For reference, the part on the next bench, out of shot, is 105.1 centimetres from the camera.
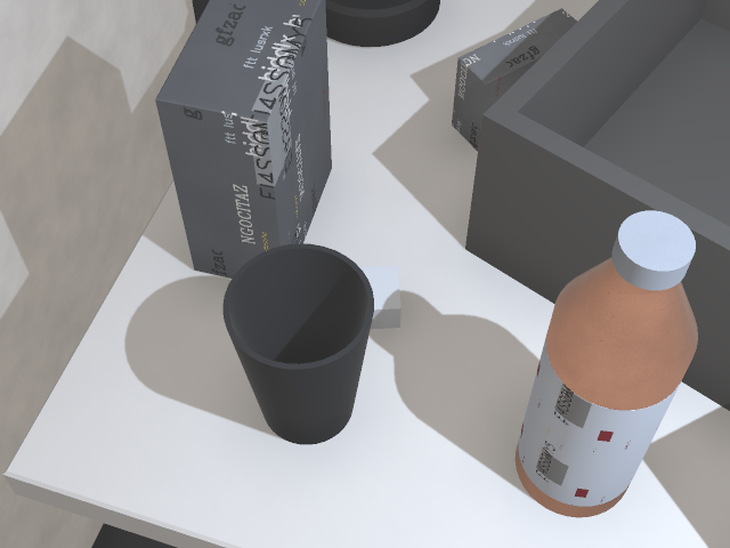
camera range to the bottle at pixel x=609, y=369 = 43.2 centimetres
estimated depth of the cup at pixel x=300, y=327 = 57.1 centimetres
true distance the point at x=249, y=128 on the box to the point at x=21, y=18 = 35.4 centimetres
